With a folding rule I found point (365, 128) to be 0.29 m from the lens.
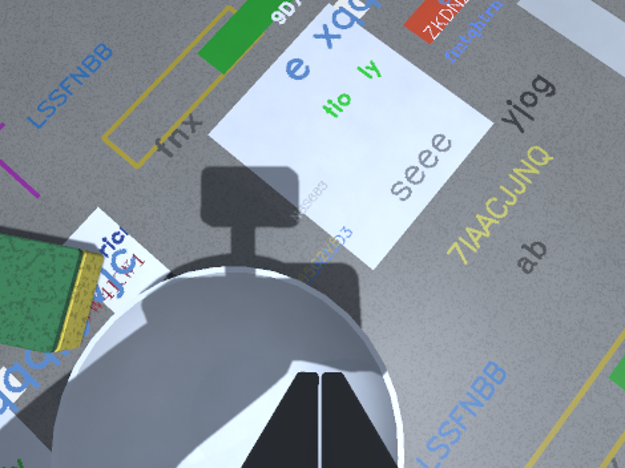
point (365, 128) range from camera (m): 0.29
